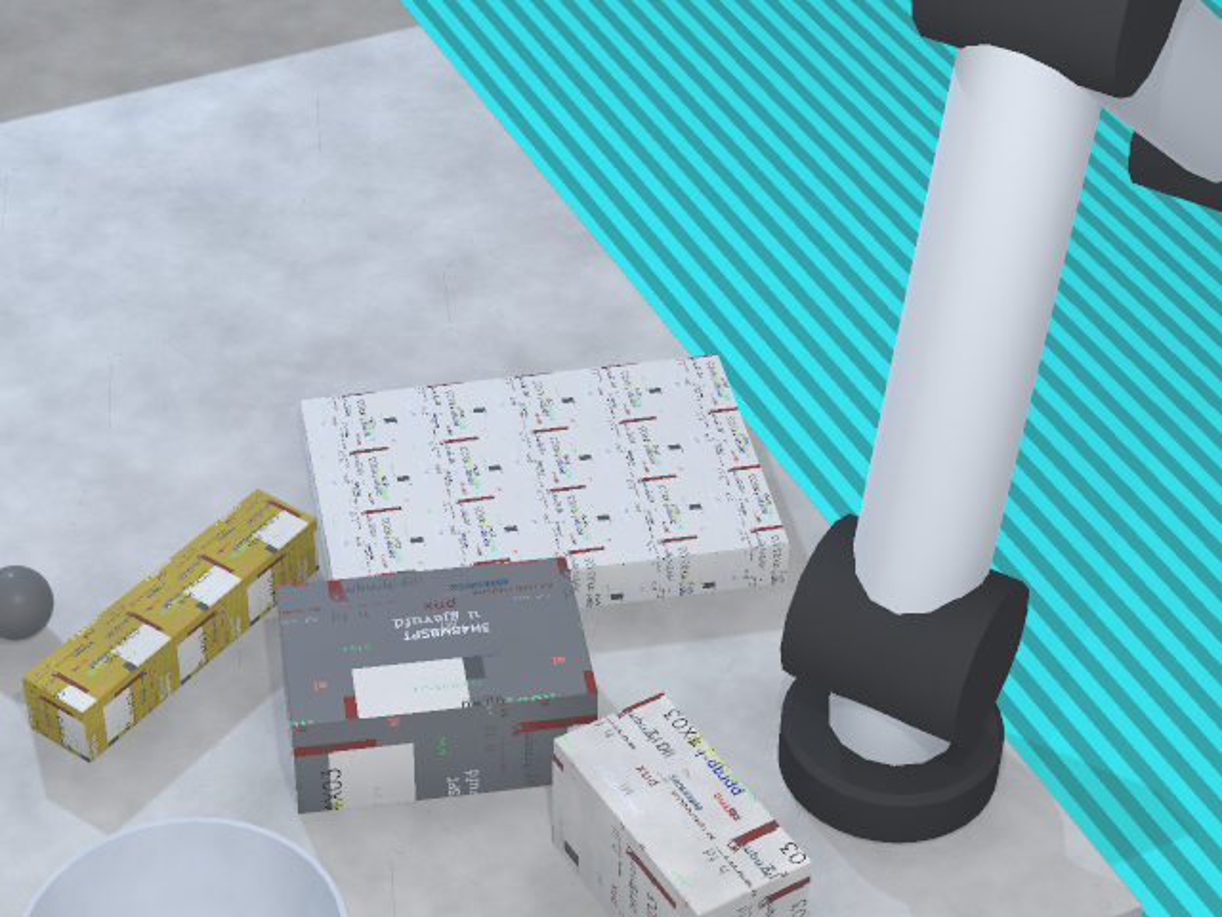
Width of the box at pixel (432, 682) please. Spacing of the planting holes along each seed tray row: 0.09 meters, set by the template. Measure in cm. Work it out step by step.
Distance: about 130.2 cm
Edges: (285, 700), (590, 666)
Apparent span = sqrt((590 - 285)^2 + (700 - 666)^2) = 307 px
Focal length: about 2650 px
True span = distance * apparent span / focal length = 130.2 * 307 / 2650 = 15.1 cm
